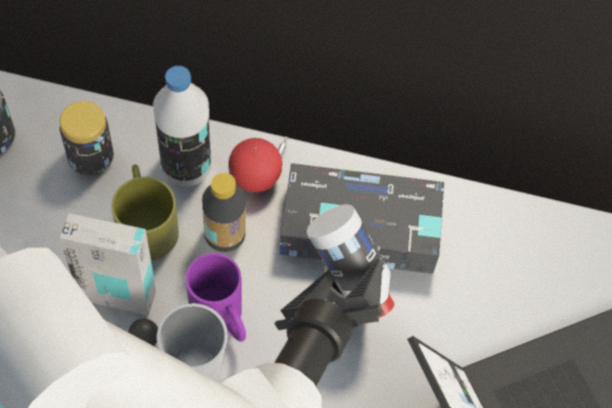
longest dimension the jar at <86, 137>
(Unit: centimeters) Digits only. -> 10
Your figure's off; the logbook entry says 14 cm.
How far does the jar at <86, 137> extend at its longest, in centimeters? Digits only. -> 14
